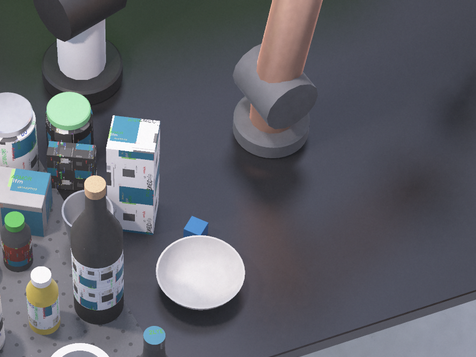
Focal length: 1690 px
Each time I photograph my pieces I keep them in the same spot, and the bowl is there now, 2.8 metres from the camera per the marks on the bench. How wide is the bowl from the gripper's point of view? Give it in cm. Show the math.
Distance from the camera = 280.0 cm (given)
Opposite edges: (156, 272), (244, 272)
Size in the image = 244 - 156 = 88 px
Real size = distance from the camera * size in the image / focal length = 280.0 * 88 / 1690 = 14.6 cm
